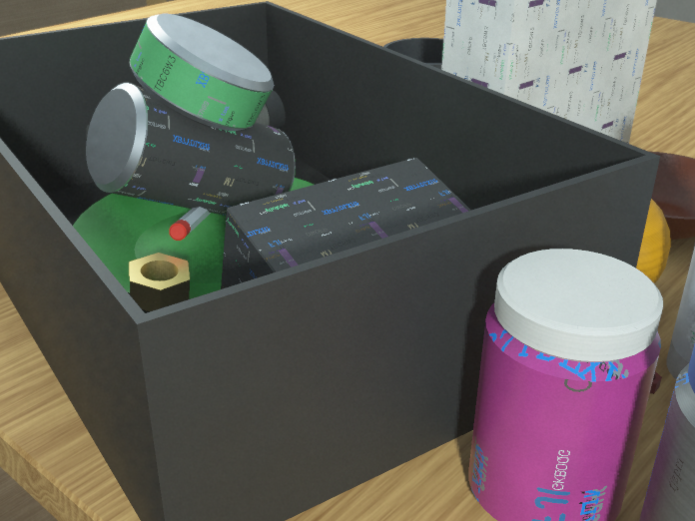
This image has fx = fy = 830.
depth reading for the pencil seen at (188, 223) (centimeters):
48.7
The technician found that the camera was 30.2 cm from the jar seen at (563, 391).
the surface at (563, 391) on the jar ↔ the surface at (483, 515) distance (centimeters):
8.6
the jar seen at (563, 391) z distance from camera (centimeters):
30.2
